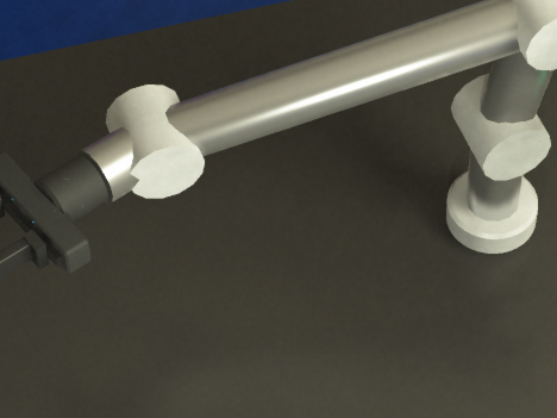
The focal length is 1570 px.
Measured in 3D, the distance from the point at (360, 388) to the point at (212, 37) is 1.7ft.
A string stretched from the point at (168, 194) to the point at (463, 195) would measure 1.1ft.
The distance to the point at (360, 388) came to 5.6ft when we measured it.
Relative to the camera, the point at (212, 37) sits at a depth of 6.6ft.
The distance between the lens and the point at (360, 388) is 5.6ft.
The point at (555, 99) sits 6.3ft from the camera.
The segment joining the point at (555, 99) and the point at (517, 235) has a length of 0.8ft.
